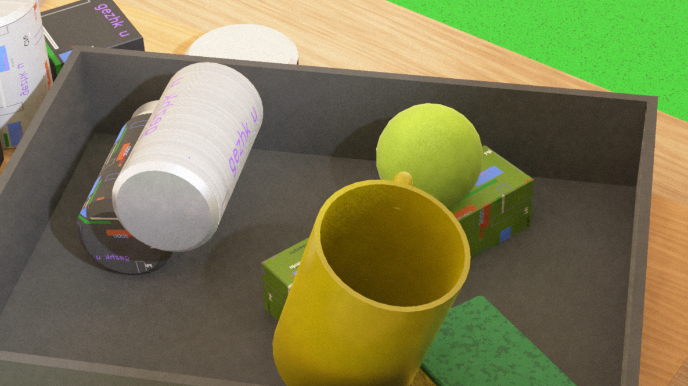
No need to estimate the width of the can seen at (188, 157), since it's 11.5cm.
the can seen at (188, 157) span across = 11.5cm
